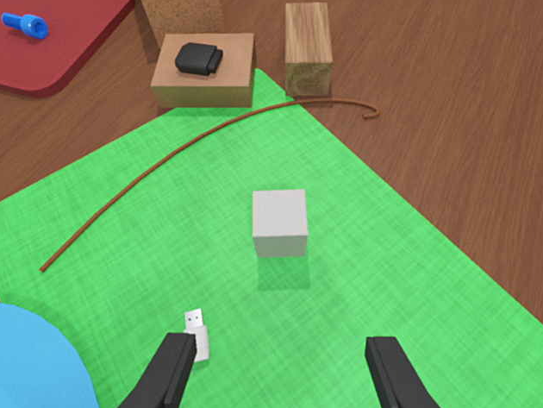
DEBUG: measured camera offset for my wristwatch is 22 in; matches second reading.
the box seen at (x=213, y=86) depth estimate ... 12.4 in
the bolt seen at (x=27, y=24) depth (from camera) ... 15 in
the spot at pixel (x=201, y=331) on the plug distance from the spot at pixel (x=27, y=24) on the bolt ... 16.4 in
